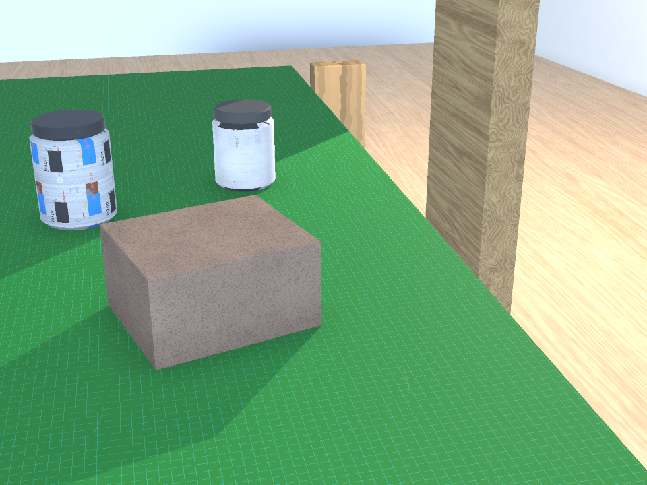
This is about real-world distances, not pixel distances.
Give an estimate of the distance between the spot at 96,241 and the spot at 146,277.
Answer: I get 30 cm.
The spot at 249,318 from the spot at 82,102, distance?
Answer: About 93 cm, straight-line.
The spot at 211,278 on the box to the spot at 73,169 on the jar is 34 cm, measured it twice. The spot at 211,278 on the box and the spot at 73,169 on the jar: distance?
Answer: Straight line: 34 cm.
